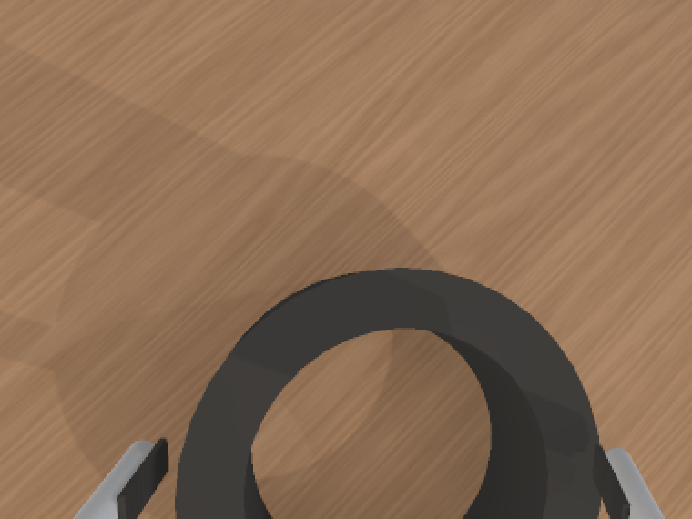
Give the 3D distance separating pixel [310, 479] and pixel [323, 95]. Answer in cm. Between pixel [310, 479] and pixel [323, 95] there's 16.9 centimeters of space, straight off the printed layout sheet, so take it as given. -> 16.9 centimeters
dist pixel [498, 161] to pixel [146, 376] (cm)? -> Roughly 18.1 centimeters
